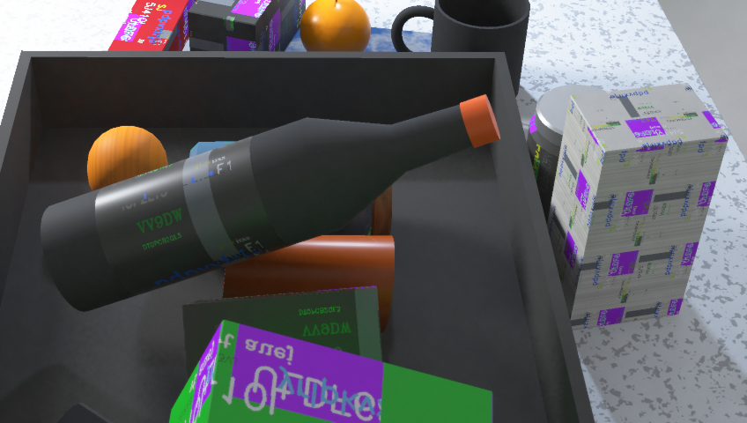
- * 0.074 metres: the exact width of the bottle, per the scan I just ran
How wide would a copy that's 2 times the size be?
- 0.148 metres
